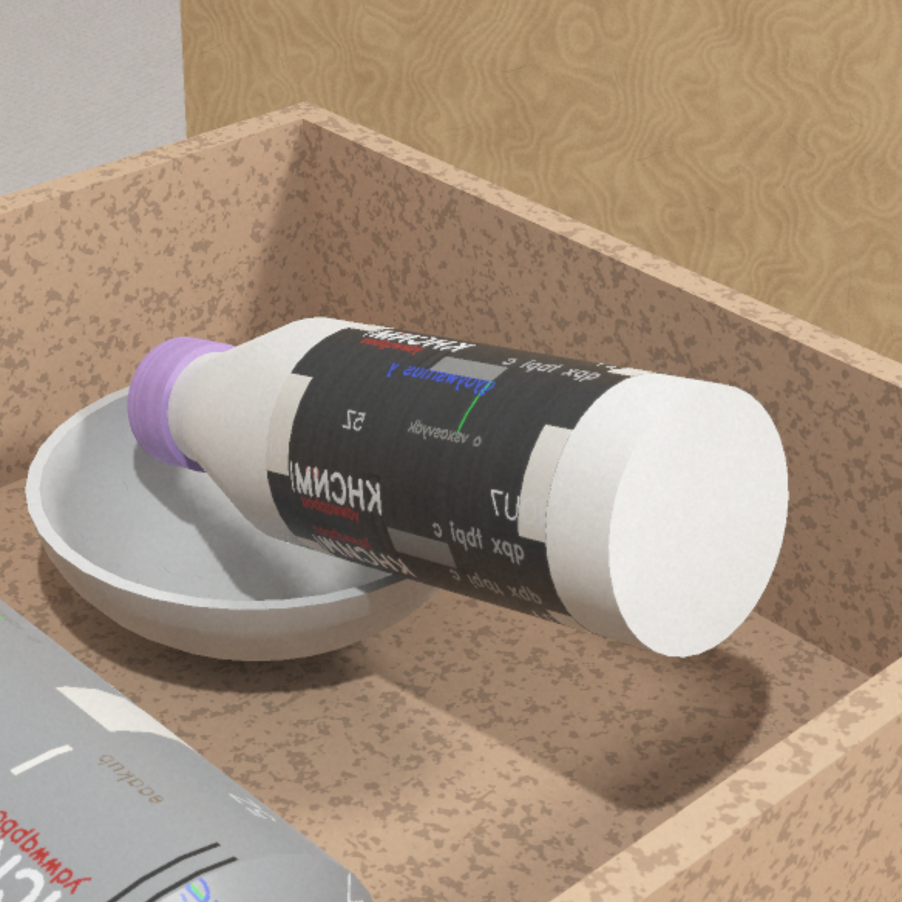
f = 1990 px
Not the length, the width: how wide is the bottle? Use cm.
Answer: 4.8 cm
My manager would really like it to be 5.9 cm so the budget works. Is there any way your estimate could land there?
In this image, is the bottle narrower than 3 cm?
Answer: No
